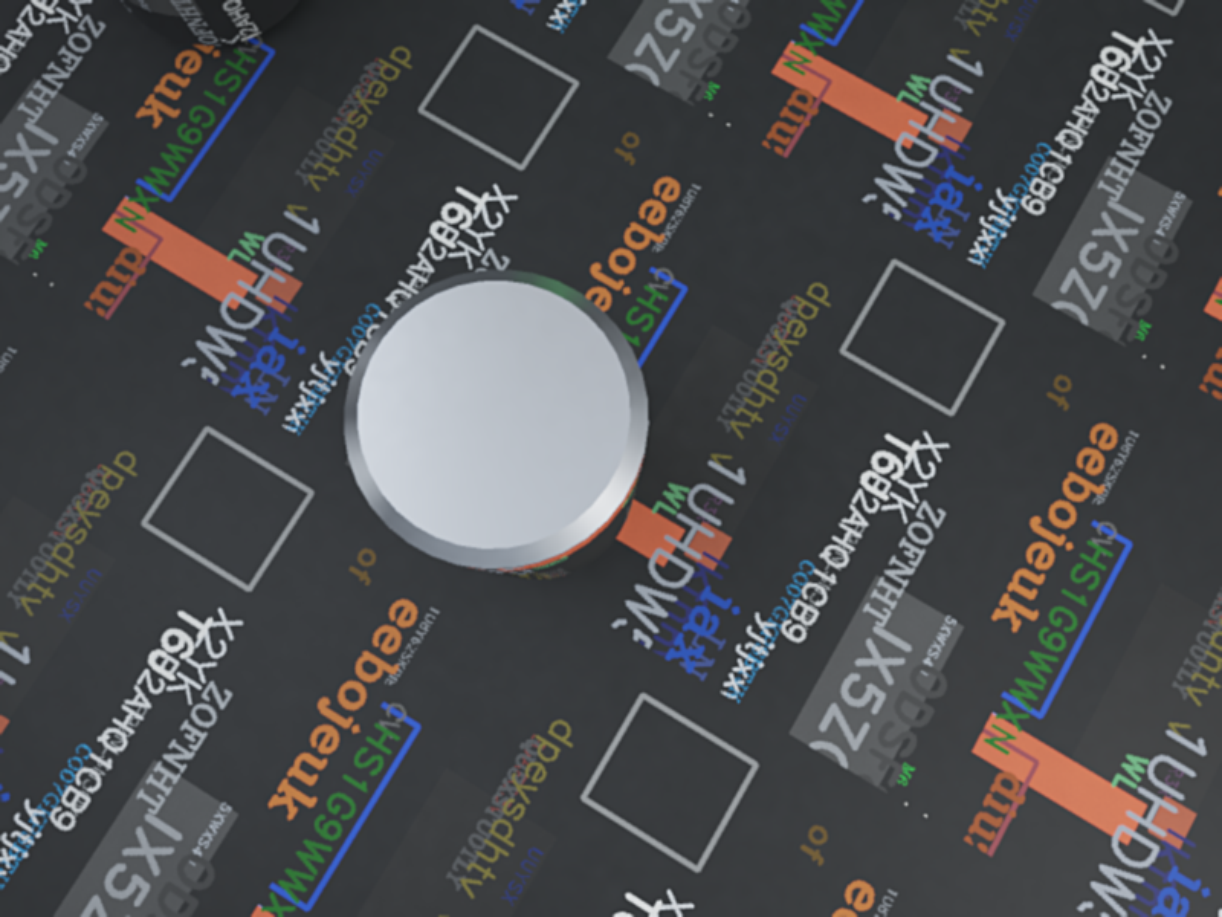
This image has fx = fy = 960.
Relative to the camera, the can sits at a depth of 8 in.
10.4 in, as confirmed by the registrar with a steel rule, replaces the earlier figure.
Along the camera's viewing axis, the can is 10.4 in out.
